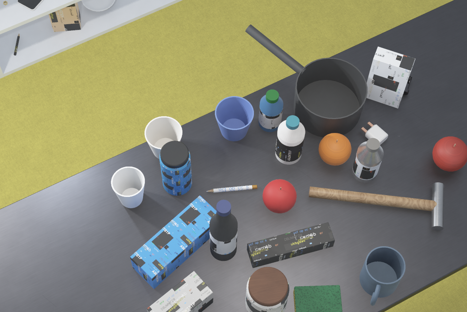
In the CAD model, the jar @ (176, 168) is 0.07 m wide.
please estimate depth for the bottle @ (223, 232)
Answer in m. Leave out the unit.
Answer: 1.96
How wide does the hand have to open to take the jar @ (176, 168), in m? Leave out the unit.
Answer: 0.07
